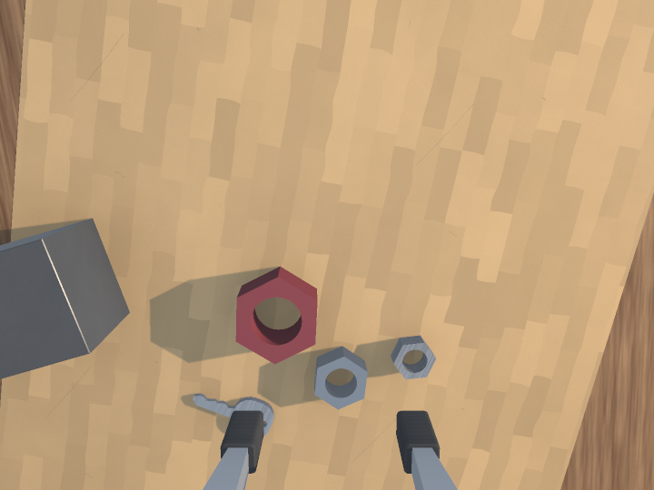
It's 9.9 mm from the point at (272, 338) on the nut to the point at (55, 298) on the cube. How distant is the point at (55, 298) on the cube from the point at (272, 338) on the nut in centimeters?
I think there's been a mix-up: it looks like 9.9 centimetres, not 9.9 mm.
